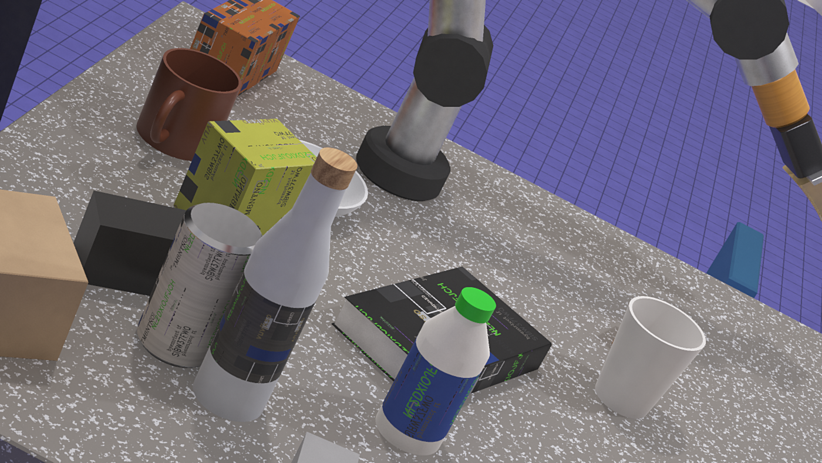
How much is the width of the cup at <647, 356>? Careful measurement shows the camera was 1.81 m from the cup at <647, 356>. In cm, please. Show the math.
Depth ≈ 181.0 cm, as given
Edge pixels: (616, 334), (673, 382)
Apparent size = √((673 - 616)² + (382 - 334)²) = 75 px
Focal length ≈ 1630 px
Physical size = depth · apparent size / focal length = 181.0 · 75 / 1630 = 8.3 cm
